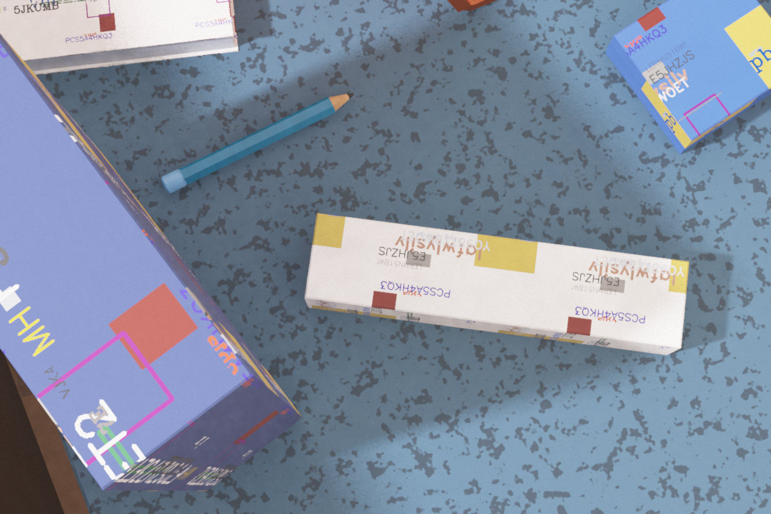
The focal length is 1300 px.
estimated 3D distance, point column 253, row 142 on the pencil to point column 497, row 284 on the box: 15cm
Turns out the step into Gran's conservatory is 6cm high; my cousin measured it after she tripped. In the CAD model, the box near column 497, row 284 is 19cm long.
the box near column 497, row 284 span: 19cm
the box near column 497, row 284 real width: 5cm
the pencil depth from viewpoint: 70cm
